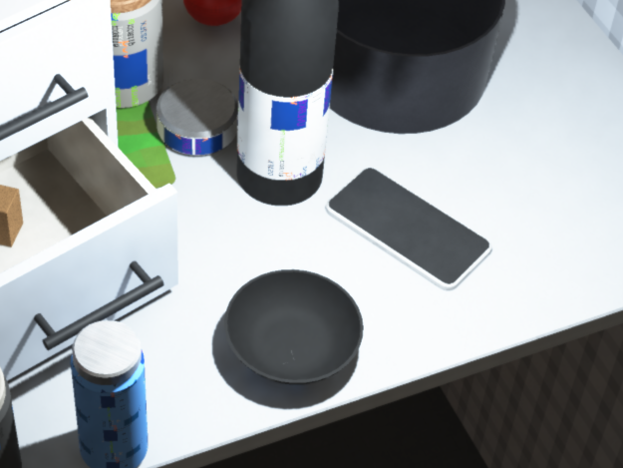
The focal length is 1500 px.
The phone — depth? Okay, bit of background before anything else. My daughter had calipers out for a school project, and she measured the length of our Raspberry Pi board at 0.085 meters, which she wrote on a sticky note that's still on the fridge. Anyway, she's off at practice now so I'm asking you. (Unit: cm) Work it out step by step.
Physical size ≈ 15.4 cm
Edge pixels: (345, 185), (472, 269)
Size in the image = √((472 − 345)² + (269 − 185)²) = 152 px
Distance = focal length × physical size ÷ size in the image = 1500 × 15.4 ÷ 152 = 152.0 cm
